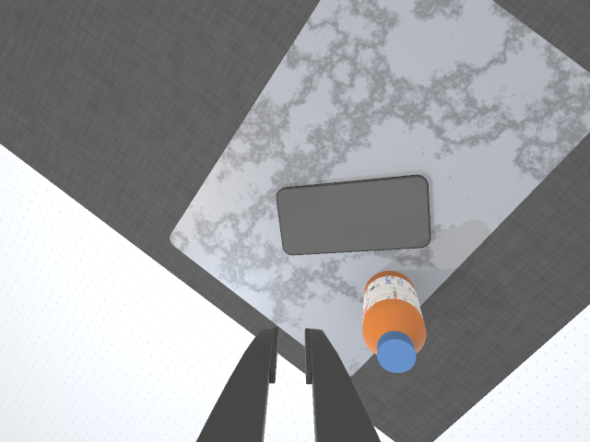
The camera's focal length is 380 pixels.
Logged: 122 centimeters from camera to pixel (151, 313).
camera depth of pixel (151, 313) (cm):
122
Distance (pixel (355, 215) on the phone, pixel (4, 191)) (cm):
134
